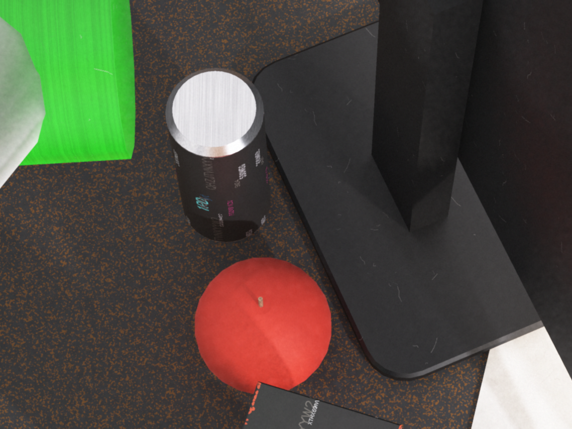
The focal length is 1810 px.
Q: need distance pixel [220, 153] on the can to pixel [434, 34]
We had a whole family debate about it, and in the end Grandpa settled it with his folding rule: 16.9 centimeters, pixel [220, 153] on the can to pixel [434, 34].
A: The distance from pixel [220, 153] on the can to pixel [434, 34] is 16.9 centimeters.
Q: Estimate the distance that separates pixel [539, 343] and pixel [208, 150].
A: The straight-line distance between pixel [539, 343] and pixel [208, 150] is 23.7 centimeters.
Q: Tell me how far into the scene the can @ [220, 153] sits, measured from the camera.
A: The z-distance from the camera to the can @ [220, 153] is 96.8 centimeters.
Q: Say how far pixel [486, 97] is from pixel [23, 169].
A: The straight-line distance between pixel [486, 97] and pixel [23, 169] is 33.6 centimeters.
